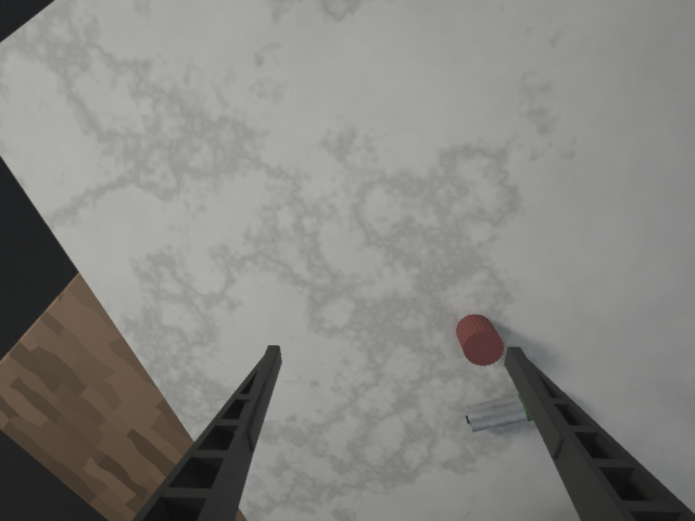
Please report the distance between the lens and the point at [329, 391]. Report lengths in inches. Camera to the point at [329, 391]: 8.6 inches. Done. 8.6 inches
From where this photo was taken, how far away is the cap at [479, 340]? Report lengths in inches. 6.9 inches
